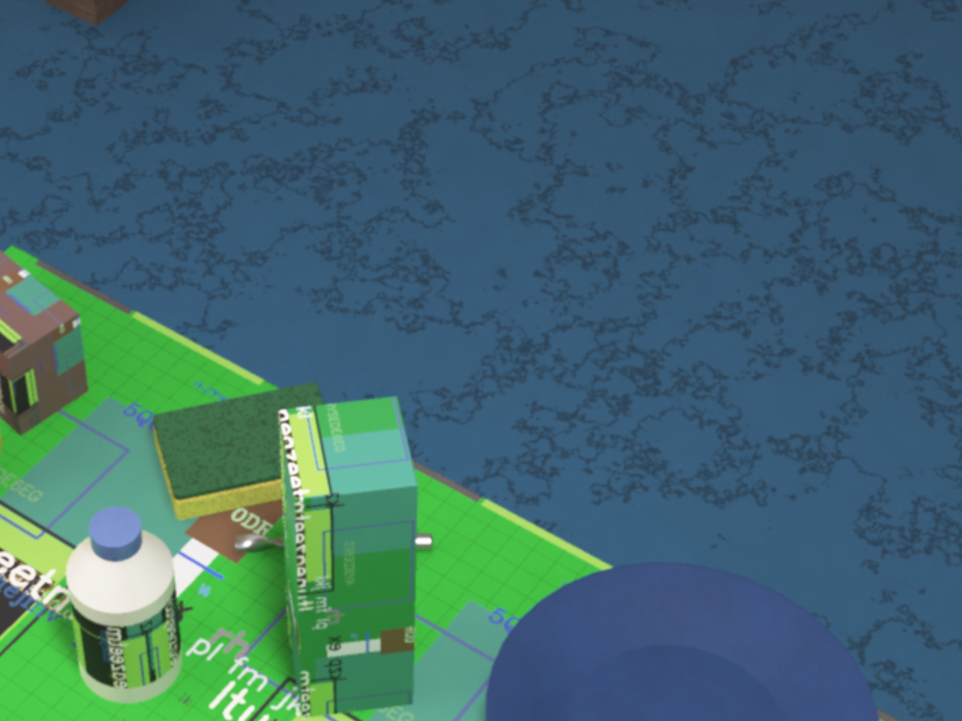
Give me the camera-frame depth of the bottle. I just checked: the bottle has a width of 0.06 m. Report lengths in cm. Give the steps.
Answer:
Physical size ~ 6.0 cm (given)
Edges: (71, 610), (175, 598)
Size in the image = sqrt((175 - 71)**2 + (610 - 598)**2) = 105 px
Focal length ~ 2250 px
Distance = focal length * physical size / size in the image = 2250 * 6.0 / 105 = 128.6 cm
